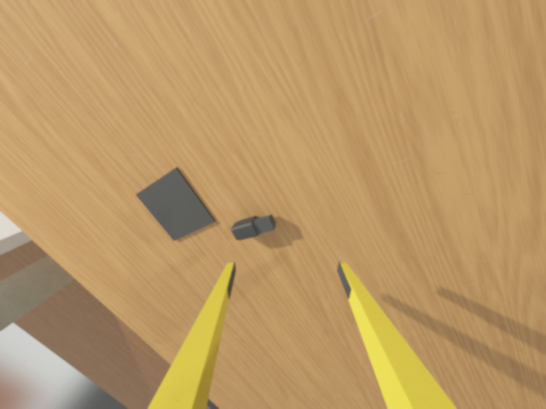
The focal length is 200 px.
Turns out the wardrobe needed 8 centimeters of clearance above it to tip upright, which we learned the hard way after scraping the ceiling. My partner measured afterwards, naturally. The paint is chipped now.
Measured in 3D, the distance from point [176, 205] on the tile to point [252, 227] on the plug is 8.8 centimeters.
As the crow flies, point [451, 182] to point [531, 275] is 11.2 centimeters.
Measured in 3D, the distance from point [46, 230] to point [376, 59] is 42.6 centimeters.
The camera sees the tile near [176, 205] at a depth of 20.8 centimeters.
